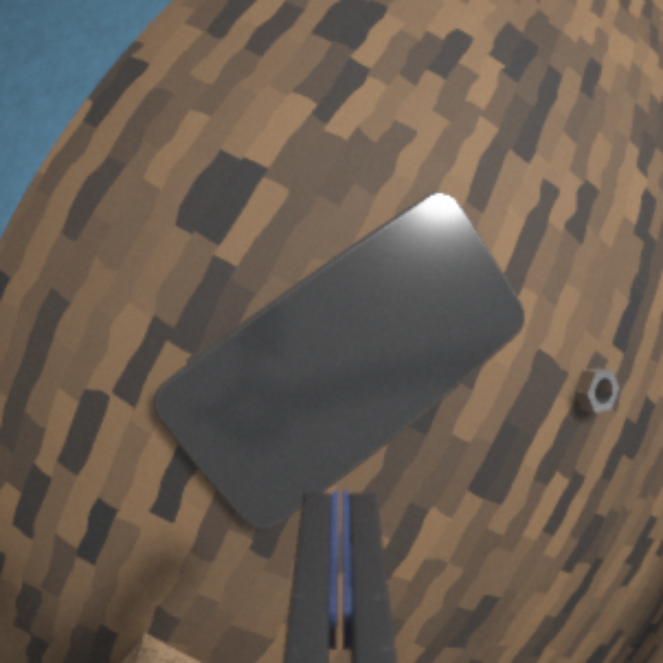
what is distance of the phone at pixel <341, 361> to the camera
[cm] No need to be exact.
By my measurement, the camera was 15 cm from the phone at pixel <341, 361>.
15 cm
